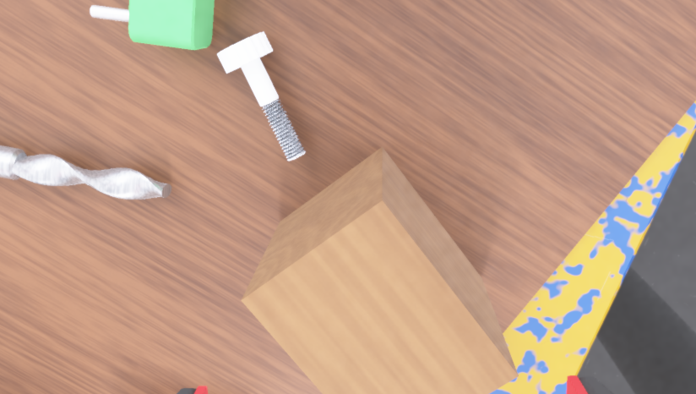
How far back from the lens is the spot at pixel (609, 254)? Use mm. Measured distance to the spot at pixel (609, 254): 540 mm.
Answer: Using the given value, 540 mm.
